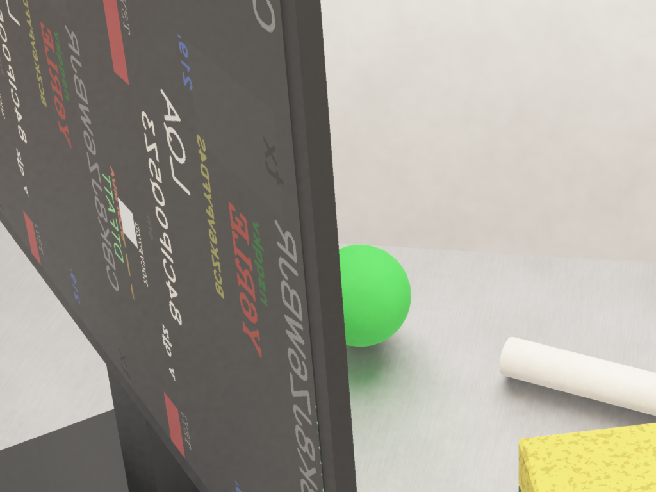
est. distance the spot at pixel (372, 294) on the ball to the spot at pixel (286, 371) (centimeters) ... 42.3
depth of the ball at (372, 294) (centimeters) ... 93.9
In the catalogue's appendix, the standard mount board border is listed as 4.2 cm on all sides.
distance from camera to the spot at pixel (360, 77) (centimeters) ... 119.5
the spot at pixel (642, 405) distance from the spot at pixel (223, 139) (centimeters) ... 46.4
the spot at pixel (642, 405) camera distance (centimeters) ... 88.8
